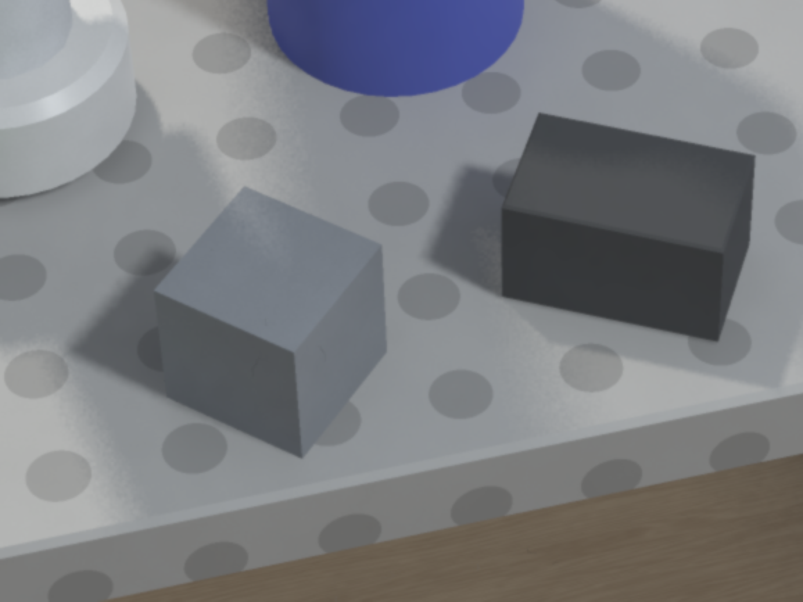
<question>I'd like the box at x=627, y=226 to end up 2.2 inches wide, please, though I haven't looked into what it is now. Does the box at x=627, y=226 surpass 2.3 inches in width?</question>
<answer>Yes.</answer>
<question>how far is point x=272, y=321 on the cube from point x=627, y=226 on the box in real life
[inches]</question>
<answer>3.9 inches.</answer>
